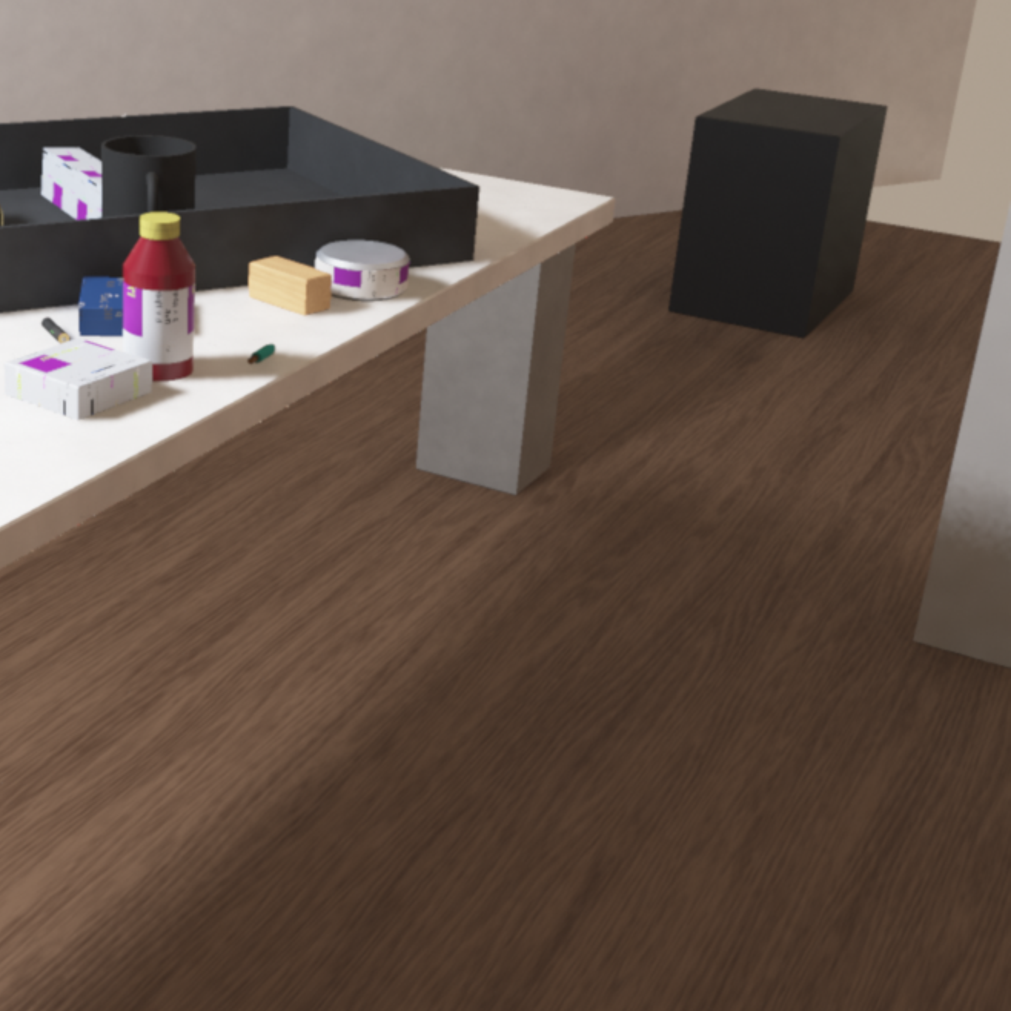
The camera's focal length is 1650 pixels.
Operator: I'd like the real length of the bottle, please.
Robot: 0.13 m
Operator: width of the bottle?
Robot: 0.05 m
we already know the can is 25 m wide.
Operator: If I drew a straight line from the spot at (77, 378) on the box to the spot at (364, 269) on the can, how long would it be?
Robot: 0.37 m
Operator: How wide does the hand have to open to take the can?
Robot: It looks closer to 0.08 m, so I'd double-check that 25 m.
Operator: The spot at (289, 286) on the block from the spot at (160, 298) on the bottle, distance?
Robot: 0.22 m
